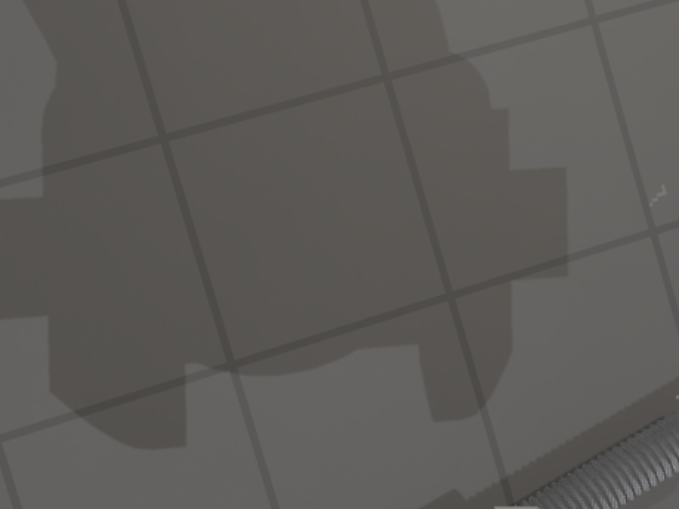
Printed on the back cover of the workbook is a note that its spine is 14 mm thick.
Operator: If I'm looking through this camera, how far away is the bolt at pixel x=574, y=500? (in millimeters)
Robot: 142
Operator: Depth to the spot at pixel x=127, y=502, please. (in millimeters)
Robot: 141
